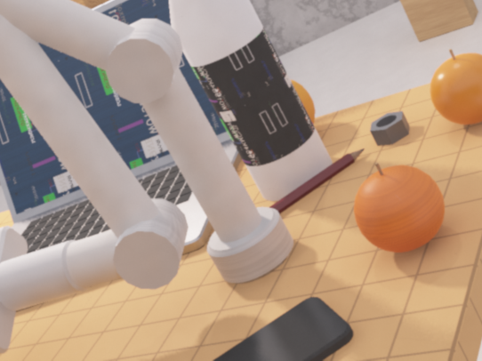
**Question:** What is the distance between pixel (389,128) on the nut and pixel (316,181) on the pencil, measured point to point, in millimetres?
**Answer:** 85 millimetres.

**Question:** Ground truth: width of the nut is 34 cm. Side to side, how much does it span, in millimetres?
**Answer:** About 34 millimetres, going by the photo. Is 34 cm a typo?

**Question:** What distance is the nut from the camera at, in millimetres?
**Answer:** 863 millimetres.

